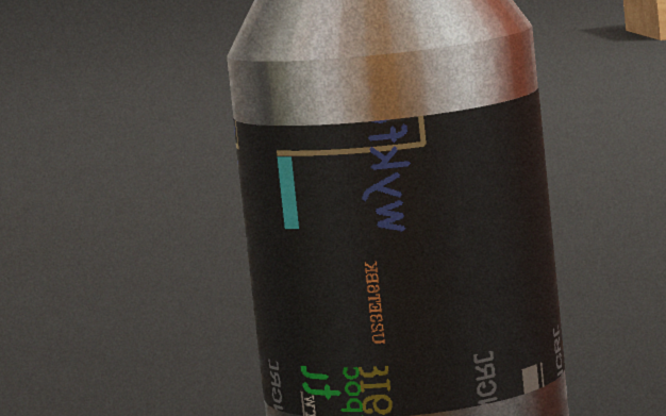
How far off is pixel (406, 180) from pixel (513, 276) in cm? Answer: About 2.6 cm apart.
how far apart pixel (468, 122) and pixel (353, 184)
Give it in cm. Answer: Roughly 2.2 cm.
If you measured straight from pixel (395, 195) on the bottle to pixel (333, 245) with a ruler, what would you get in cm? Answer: Straight line: 1.4 cm.
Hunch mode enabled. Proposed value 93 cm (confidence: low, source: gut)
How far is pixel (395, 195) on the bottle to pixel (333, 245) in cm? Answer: approx 1.4 cm
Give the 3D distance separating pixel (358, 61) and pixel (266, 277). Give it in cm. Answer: Roughly 4.3 cm.
